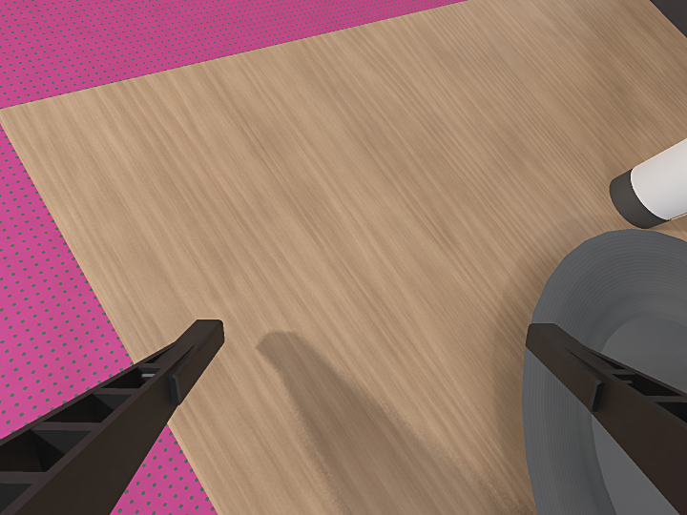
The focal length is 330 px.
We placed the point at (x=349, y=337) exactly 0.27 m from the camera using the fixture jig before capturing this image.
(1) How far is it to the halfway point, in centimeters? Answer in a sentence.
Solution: That would be 13.5 cm.
